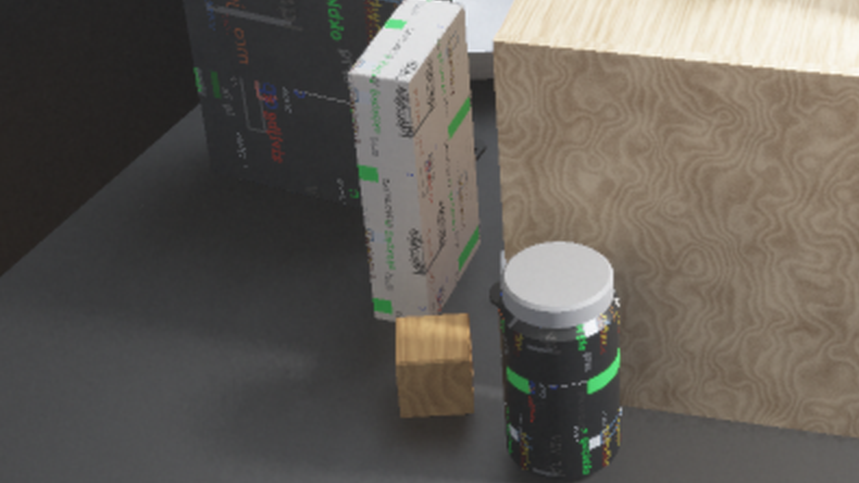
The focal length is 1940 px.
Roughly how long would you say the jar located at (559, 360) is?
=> I make the jar located at (559, 360) about 13.4cm.
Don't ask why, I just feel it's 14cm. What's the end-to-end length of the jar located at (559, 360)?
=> That's around 13.4cm.
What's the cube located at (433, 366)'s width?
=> roughly 4.2cm
